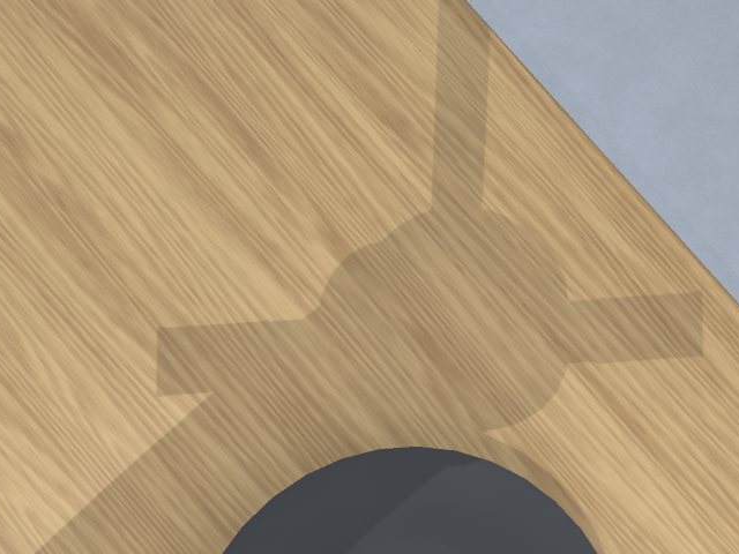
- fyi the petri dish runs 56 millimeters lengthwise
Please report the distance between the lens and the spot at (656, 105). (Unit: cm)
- Approximately 119.9cm
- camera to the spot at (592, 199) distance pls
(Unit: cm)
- Approximately 31.6cm
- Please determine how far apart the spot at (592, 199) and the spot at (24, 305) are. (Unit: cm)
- Approximately 22cm
